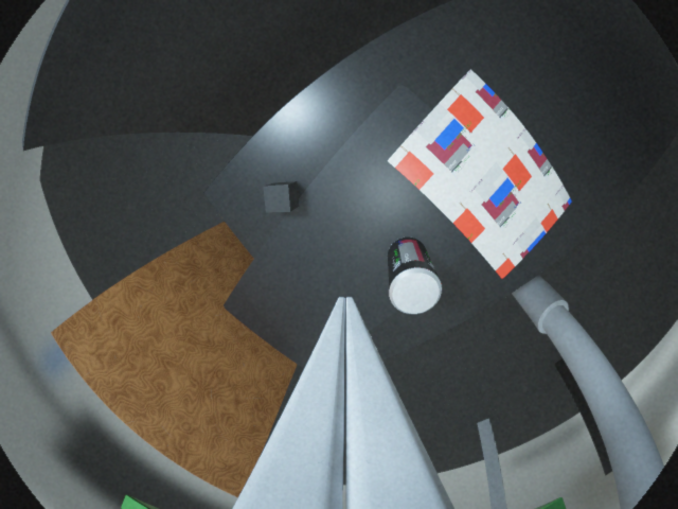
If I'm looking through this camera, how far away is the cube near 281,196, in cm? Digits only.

34.4

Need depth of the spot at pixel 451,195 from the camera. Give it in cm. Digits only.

34

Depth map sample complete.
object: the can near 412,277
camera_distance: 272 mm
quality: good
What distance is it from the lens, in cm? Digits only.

27.2

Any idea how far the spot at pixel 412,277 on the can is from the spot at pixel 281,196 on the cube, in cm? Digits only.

21.7

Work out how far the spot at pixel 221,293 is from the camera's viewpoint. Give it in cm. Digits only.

65.1

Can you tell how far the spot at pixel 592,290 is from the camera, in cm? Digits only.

119.3

